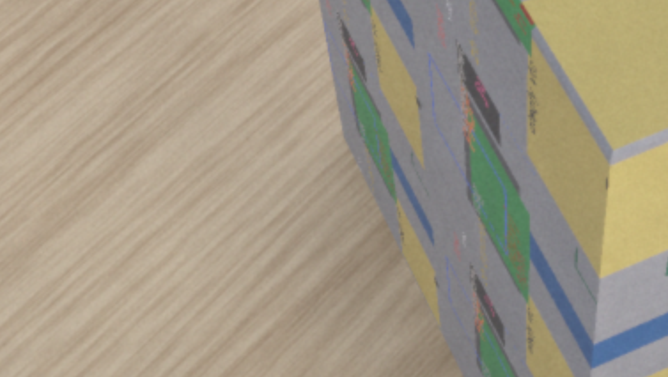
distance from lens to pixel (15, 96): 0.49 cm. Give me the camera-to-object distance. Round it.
I think there's been a mix-up: it looks like 0.49 metres, not 0.49 cm.
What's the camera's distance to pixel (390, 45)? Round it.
0.34 metres
